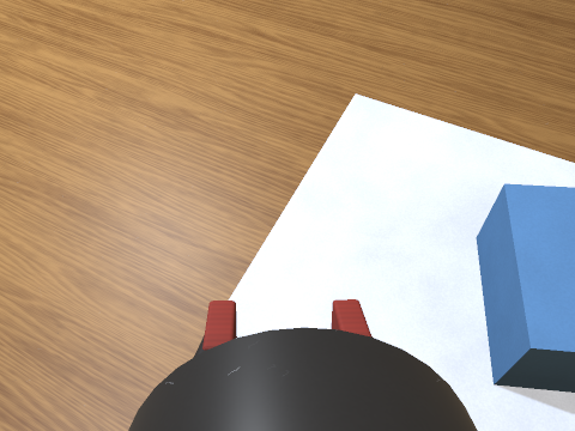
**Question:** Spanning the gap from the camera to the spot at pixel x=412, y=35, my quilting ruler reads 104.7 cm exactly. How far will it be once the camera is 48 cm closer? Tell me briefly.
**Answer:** It works out to 56.7 cm.

